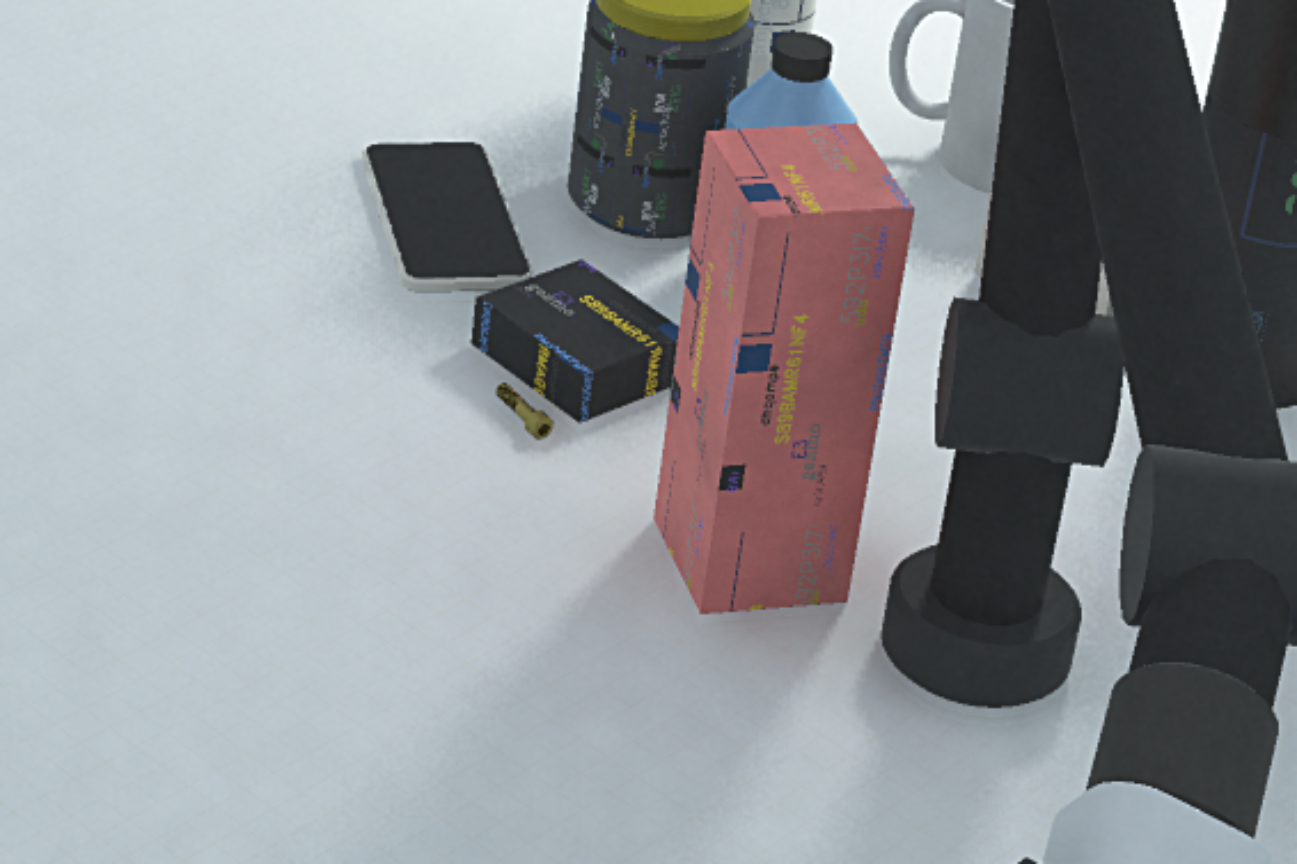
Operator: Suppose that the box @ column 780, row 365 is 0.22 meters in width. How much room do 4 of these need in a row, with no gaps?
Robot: 0.88 meters
